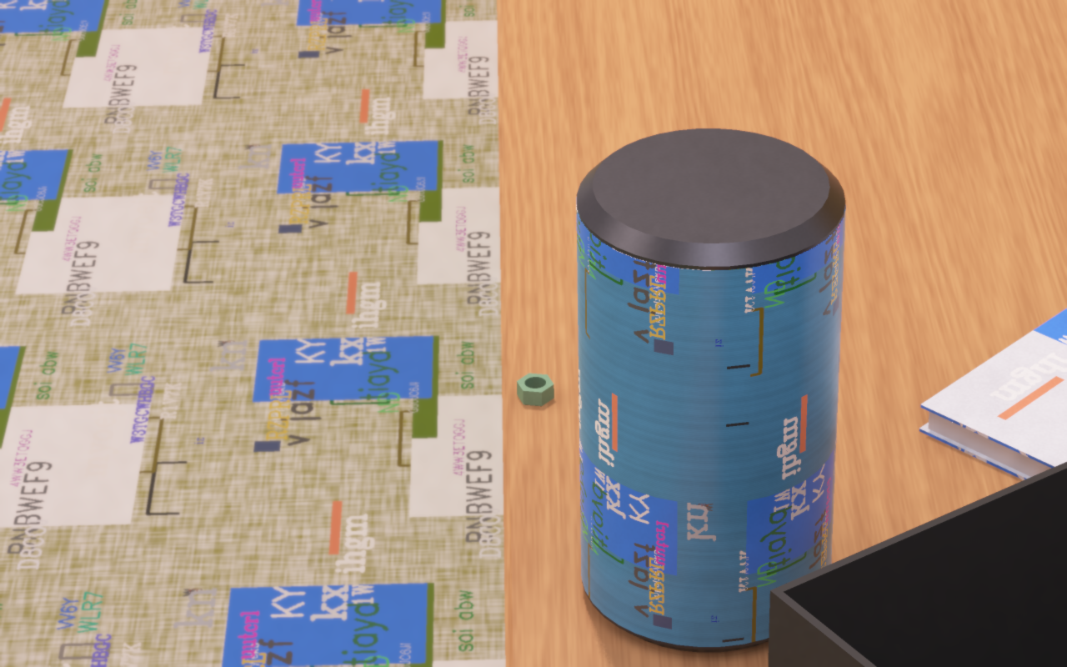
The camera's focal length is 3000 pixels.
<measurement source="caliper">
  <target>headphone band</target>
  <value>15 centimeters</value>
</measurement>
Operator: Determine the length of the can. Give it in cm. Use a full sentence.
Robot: The span of the can along its longest direction is 13.4 cm.
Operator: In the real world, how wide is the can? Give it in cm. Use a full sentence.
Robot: For the can, the width is 6.5 cm.
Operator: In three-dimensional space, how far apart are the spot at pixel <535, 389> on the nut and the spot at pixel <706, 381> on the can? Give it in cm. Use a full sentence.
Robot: Taking depth into account, the spot at pixel <535, 389> on the nut and the spot at pixel <706, 381> on the can are 15.2 cm apart.
